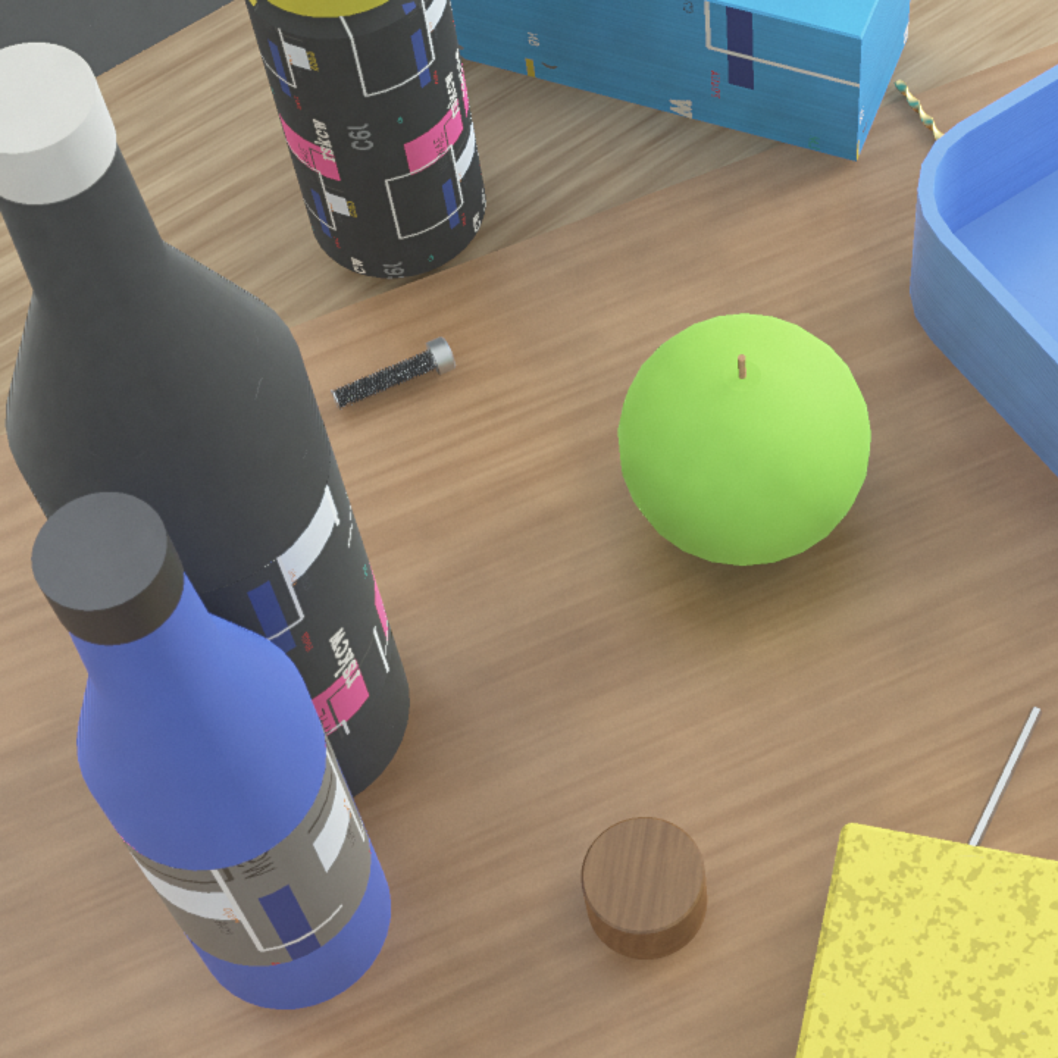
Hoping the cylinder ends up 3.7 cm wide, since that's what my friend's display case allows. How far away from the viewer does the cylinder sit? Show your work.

True size ≈ 3.6 cm
Edge pixels: (586, 900), (704, 876)
Size in the image = sqrt((704 - 586)^2 + (900 - 876)^2) = 120 px
Focal length ≈ 2290 px
Distance from the camera = focal length * true size / size in the image = 2290 * 3.6 / 120 = 68.7 cm
